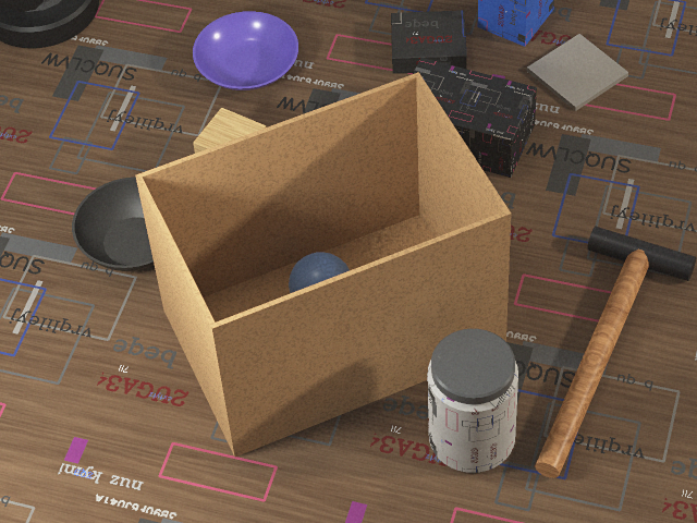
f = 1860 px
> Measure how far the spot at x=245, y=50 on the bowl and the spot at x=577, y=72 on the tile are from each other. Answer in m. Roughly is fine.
Approximately 0.4m.
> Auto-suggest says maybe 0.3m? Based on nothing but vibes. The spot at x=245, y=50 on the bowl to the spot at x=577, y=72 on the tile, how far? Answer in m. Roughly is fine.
Approximately 0.4m.
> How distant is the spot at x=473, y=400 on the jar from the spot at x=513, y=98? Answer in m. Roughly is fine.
Approximately 0.4m.
